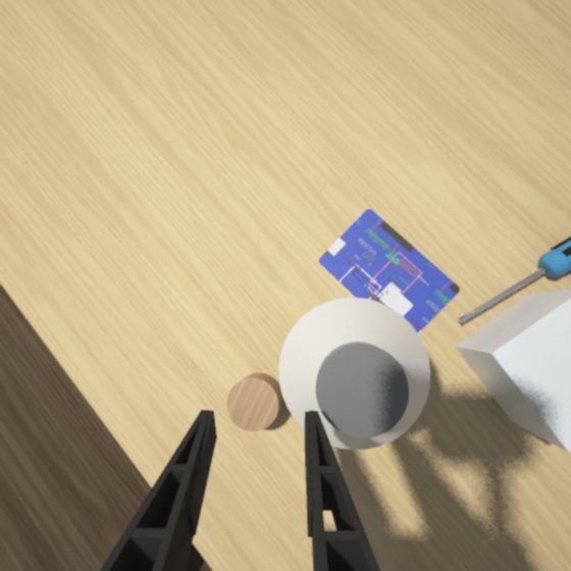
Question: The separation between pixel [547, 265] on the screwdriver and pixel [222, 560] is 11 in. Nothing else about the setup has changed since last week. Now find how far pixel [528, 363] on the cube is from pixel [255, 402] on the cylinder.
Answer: around 5.9 in

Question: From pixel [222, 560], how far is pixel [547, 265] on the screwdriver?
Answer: 11 in

